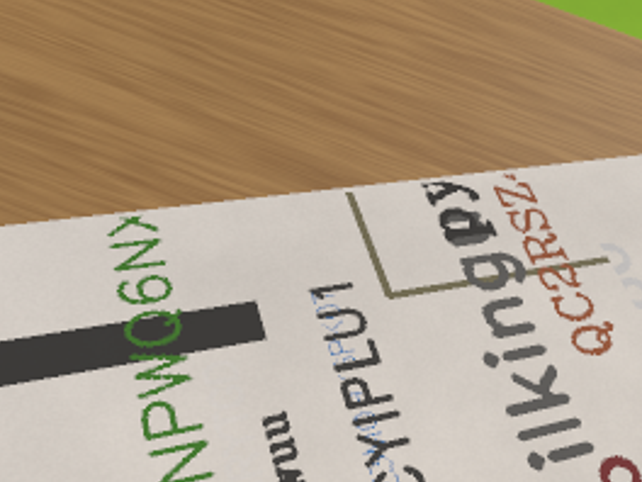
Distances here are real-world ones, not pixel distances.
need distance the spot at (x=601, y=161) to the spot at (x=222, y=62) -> 107 millimeters
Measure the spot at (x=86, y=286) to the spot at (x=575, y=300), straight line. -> 110 millimeters
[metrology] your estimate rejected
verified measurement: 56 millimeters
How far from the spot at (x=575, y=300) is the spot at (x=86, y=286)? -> 56 millimeters
